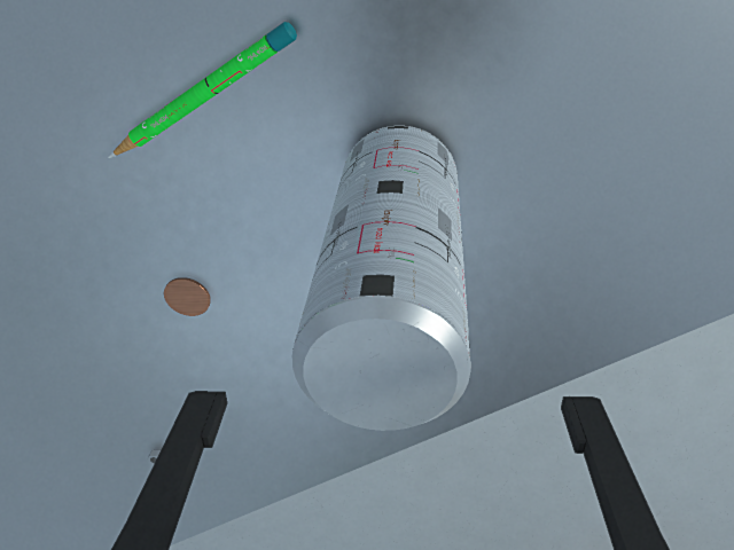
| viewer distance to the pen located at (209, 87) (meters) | 0.263 |
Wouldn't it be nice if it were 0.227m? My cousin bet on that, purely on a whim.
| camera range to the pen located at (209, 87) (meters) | 0.263 |
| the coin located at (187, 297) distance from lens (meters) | 0.339 |
